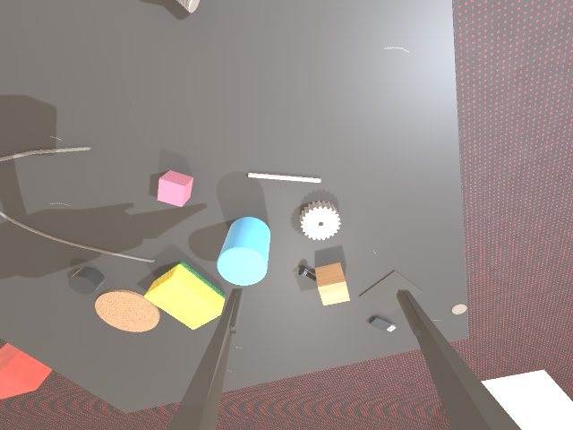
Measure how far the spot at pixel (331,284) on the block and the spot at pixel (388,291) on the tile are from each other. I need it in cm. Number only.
11.1
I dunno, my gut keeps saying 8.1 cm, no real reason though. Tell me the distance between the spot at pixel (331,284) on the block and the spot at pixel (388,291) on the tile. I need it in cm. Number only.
11.1
